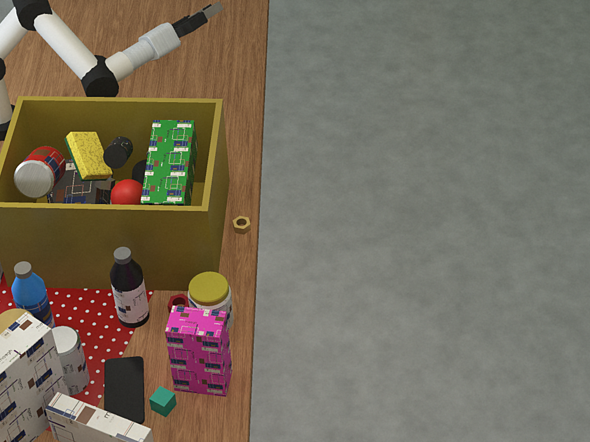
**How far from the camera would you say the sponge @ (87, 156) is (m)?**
Roughly 2.25m

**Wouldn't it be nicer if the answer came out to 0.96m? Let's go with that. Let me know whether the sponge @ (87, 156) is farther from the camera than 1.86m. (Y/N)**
Y

